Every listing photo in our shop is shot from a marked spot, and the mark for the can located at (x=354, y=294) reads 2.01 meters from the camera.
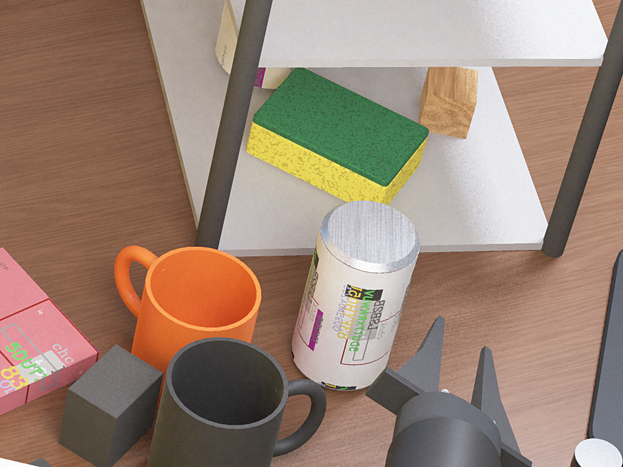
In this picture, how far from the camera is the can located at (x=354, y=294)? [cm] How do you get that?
Distance from the camera = 201.0 cm (your figure)
Answer: 201.0 cm
